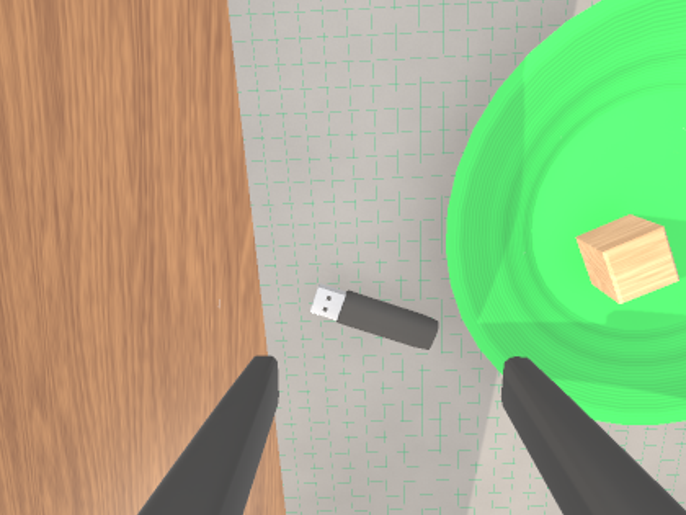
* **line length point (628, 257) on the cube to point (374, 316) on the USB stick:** 9.5 cm
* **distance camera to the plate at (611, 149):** 15.5 cm
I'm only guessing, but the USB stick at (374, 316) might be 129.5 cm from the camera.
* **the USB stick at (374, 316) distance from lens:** 17.6 cm
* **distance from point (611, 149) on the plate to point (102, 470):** 27.3 cm
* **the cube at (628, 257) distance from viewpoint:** 14.5 cm
